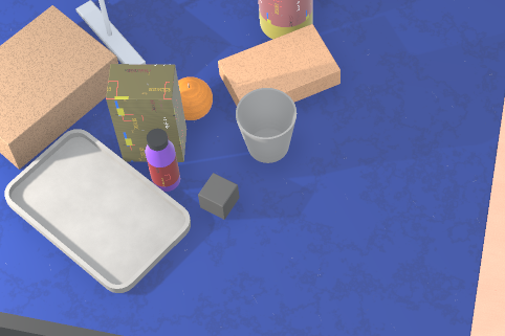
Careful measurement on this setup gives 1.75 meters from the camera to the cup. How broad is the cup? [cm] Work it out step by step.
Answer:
Depth = 175.0 cm (your figure)
Endpoints: (238, 125), (293, 125)
Apparent span = 293 - 238 = 55 px
Focal length ≈ 1160 px
Actual span = depth * apparent span / focal length = 175.0 * 55 / 1160 = 8.3 cm
